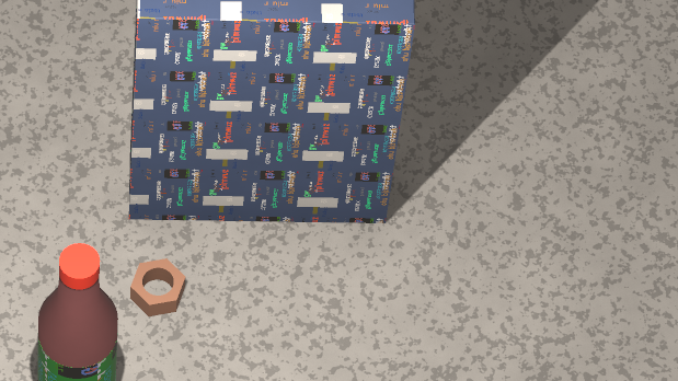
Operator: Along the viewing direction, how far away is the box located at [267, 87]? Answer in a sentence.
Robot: The box located at [267, 87] sits 3.26 meters from the camera.
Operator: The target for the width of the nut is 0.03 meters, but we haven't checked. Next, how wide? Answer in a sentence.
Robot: The nut has a width of 0.04 meters.
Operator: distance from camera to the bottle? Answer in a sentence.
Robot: The camera is separated from the bottle by 3.18 meters.
